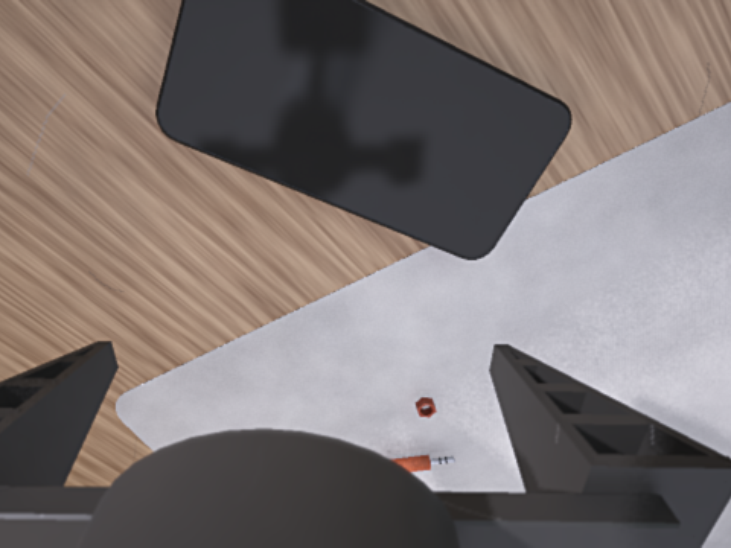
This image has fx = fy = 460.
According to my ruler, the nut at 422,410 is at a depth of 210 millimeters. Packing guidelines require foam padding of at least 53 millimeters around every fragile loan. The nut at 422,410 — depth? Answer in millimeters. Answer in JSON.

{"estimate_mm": 210}

